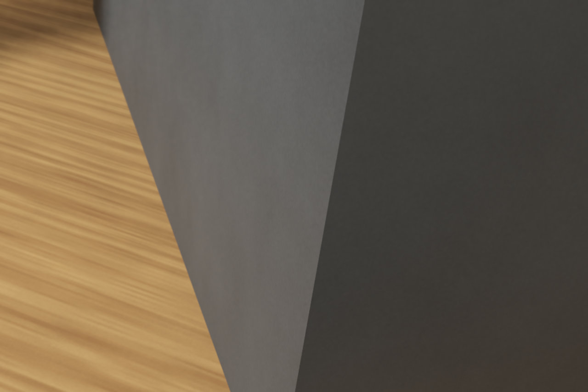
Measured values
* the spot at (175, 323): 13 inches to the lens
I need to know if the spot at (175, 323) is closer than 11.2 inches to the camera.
No.

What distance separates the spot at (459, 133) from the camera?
~8.2 inches.

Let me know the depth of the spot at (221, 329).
~12.2 inches.

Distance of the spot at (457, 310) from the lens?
~9.4 inches.

